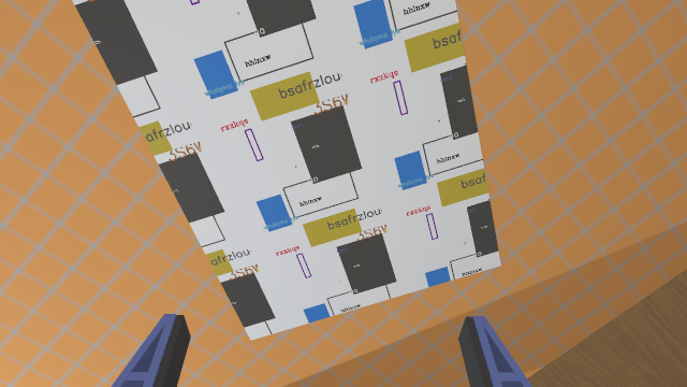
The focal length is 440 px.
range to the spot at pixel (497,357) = 12 cm.
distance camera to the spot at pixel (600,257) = 35.5 cm.
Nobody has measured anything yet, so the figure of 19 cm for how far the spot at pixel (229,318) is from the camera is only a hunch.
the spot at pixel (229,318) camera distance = 34.8 cm.
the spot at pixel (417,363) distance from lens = 38.6 cm.
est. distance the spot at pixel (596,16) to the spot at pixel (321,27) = 17.2 cm.
